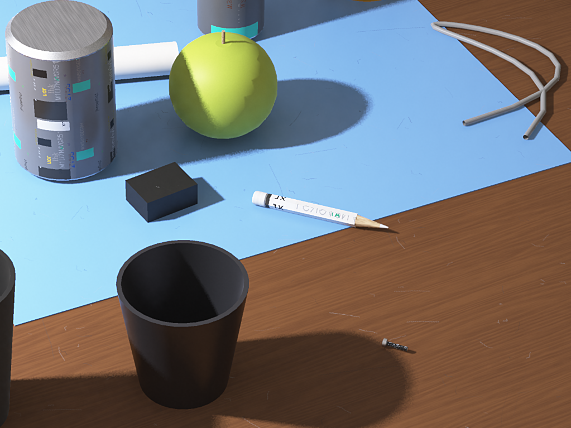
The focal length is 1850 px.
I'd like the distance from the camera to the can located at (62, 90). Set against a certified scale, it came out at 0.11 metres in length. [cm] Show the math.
Actual span = 11.0 cm (from the question)
Edge pixels: (57, 0), (66, 181)
Apparent span = √((66 - 57)² + (181 - 0)²) = 181 px
Distance from the camera = focal length × actual span / apparent span = 1850 × 11.0 / 181 = 112.4 cm
